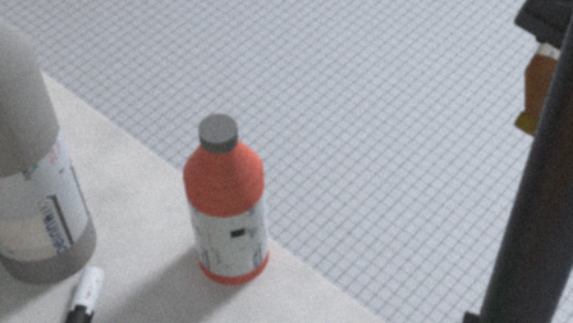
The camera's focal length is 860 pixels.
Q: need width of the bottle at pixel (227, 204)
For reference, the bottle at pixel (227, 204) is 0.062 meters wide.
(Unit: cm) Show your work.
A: Physical size = 6.2 cm, as given
No estimate is needed, so the answer is 6.2 cm.
